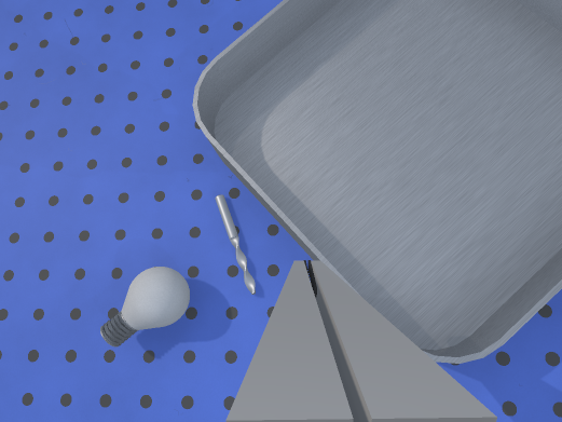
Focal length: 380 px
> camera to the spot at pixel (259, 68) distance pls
about 28.4 cm
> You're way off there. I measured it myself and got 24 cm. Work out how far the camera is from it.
24 cm
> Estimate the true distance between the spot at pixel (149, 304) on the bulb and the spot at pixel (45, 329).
about 8.3 cm
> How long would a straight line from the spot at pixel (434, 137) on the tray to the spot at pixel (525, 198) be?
about 5.8 cm
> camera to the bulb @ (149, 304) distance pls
about 18.1 cm
